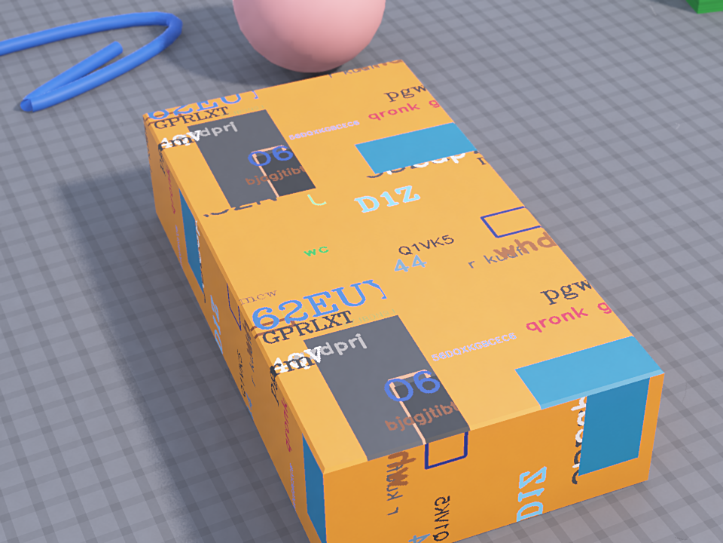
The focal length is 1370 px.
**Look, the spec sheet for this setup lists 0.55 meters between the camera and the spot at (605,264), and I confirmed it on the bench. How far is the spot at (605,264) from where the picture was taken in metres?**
0.55 m

